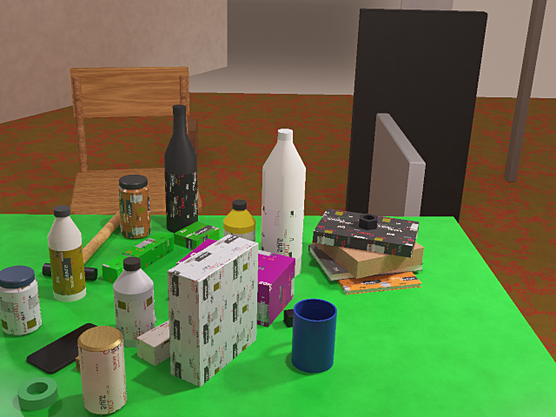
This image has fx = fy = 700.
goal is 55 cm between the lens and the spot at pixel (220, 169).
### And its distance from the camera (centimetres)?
407.2

